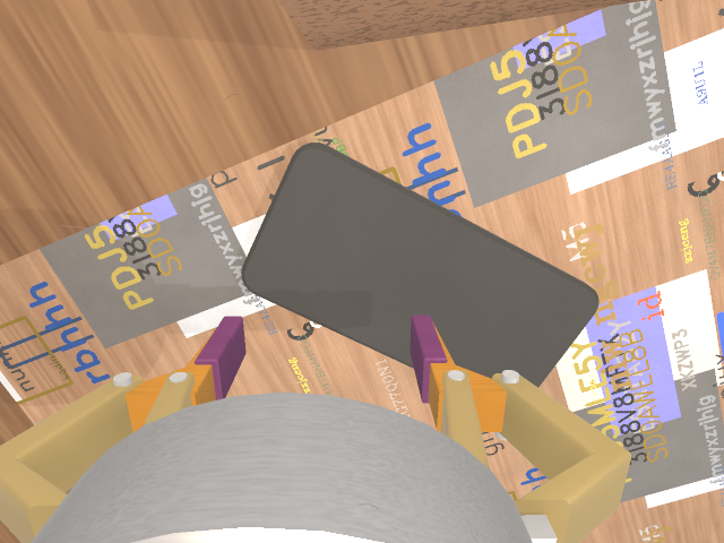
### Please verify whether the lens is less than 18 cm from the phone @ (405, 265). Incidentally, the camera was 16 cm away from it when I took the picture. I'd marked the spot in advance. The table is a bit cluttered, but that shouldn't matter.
yes

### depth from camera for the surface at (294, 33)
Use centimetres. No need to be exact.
approx. 14 cm

